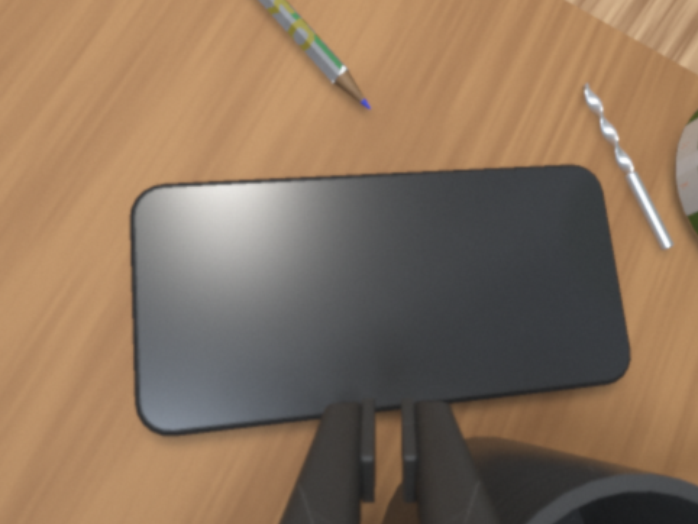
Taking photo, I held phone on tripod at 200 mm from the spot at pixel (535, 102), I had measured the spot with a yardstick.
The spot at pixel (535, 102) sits 200 mm from the camera.
